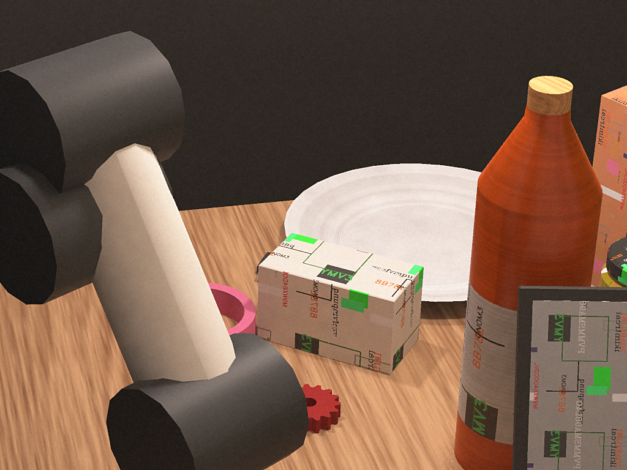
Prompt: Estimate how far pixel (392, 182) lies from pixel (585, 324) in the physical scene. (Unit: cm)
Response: about 54.6 cm

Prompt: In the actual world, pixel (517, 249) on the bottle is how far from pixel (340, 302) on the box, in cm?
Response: about 24.8 cm

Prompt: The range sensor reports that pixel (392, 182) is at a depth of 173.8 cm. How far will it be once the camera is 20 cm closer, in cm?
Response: 153.8 cm

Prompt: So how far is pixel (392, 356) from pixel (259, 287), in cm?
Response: about 13.2 cm

